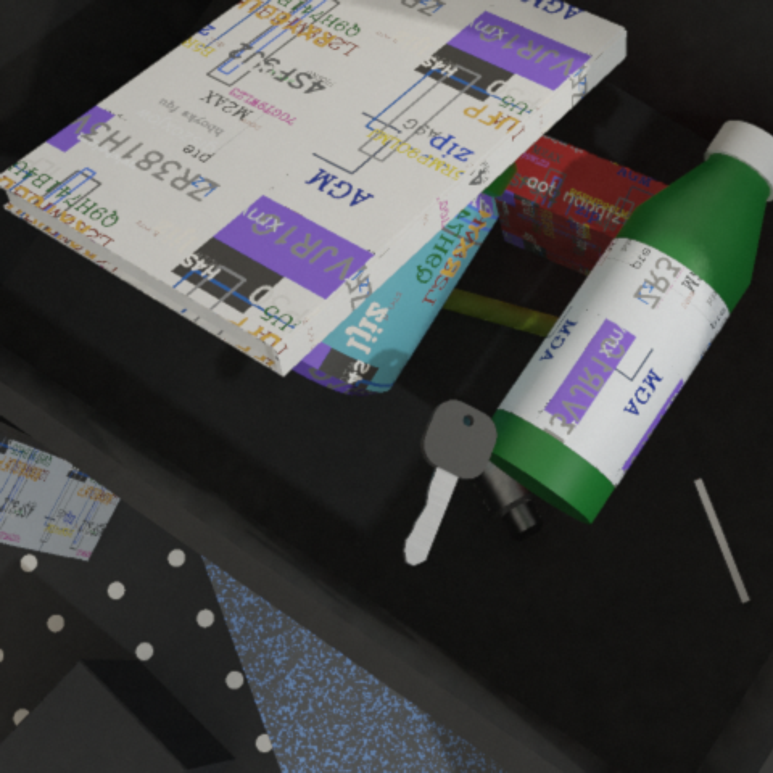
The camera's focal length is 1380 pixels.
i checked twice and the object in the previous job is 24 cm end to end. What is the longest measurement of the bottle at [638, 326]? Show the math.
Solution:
Distance ≈ 47.5 cm
Opposite edges: (529, 488), (766, 133)
Apparent size = √((766 - 529)² + (488 - 133)²) = 427 px
Actual size = distance × apparent size / focal length = 47.5 × 427 / 1380 = 14.7 cm
